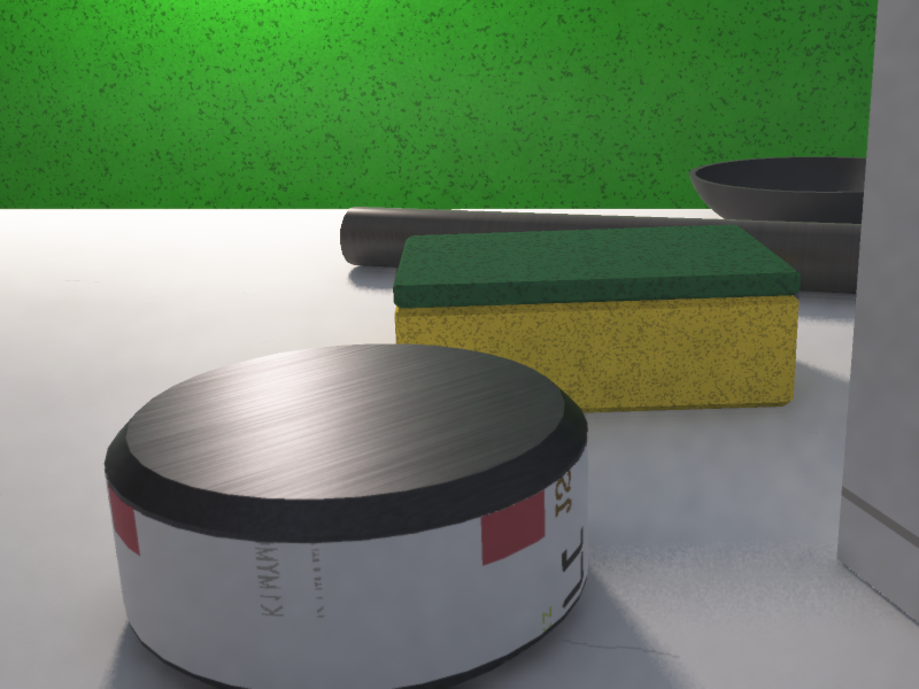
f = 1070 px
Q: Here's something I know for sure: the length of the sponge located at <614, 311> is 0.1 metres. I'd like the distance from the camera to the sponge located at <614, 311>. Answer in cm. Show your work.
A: Actual size = 10.0 cm (from the question)
Endpoints: (395, 327), (797, 314)
Apparent size = sqrt((797 - 395)^2 + (327 - 314)^2) = 402 px
Distance = focal length * actual size / apparent size = 1070 * 10.0 / 402 = 26.6 cm
